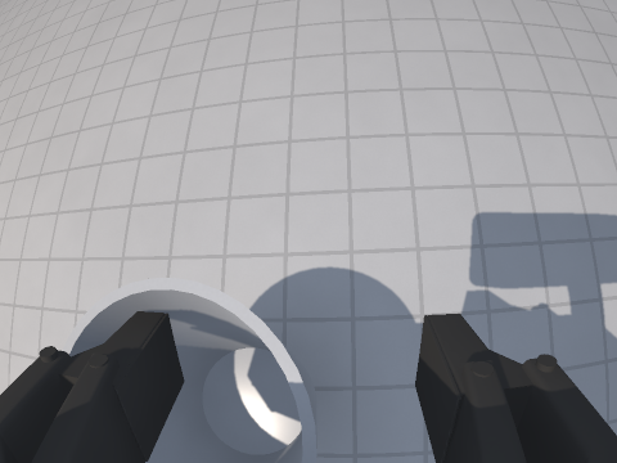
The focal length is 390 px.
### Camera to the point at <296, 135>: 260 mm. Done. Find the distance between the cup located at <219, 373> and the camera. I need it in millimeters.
The distance between the lens and the cup located at <219, 373> is 211 mm.

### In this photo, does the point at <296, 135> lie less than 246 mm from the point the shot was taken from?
no

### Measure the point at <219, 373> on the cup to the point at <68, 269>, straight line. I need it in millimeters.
The straight-line distance between the point at <219, 373> on the cup and the point at <68, 269> is 149 mm.

